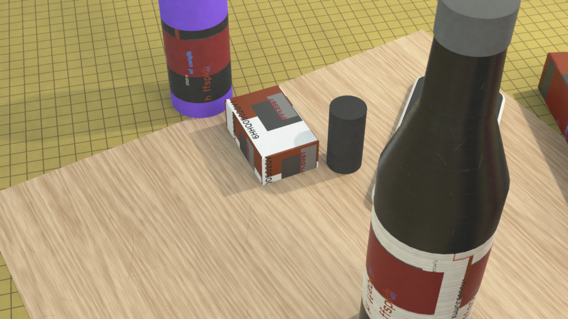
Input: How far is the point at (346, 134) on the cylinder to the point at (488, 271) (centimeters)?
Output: 12.8
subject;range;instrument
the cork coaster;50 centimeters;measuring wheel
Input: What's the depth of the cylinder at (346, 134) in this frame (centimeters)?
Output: 51.7
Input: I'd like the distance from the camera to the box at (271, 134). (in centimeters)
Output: 53.4
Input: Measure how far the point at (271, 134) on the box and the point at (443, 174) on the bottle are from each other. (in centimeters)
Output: 22.6
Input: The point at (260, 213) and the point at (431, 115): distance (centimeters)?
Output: 22.3
